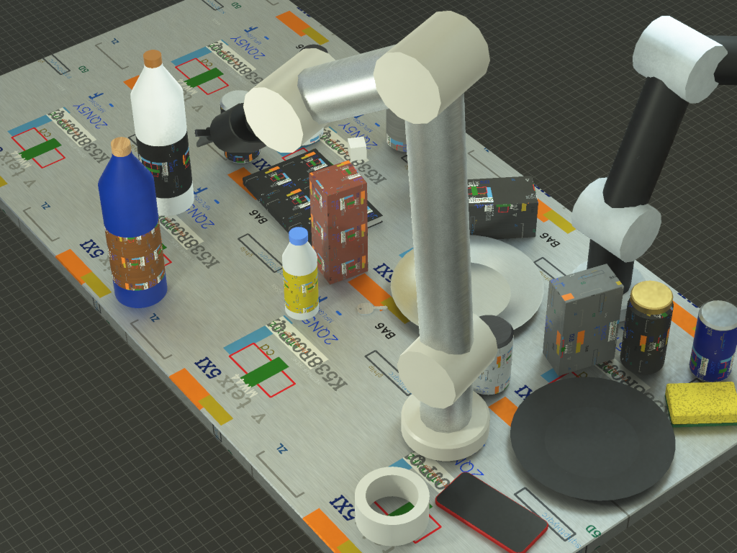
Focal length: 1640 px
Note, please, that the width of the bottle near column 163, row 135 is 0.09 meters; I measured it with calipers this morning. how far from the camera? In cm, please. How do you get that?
True span: about 9.0 cm (your figure)
Edge pixels: (135, 136), (186, 129)
Span in pixels = sqrt((186 - 135)^2 + (136 - 129)^2) = 51 px
Distance = focal length * true span / span in pixels = 1640 * 9.0 / 51 = 289.4 cm
